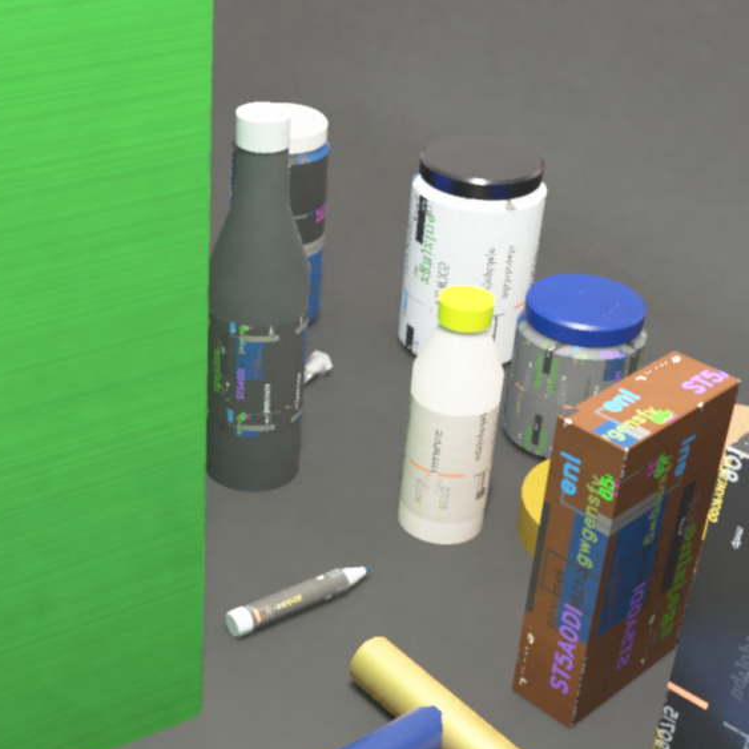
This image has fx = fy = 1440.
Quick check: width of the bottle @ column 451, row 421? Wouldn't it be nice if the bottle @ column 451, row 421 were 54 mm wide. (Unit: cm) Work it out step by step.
Distance ≈ 80.5 cm
Endpoints: (409, 408), (497, 420)
Size in pixels = √((497 − 409)² + (420 − 408)²) = 89 px
Actual size = distance × size in pixels ÷ focal length = 80.5 × 89 ÷ 1440 = 5.0 cm
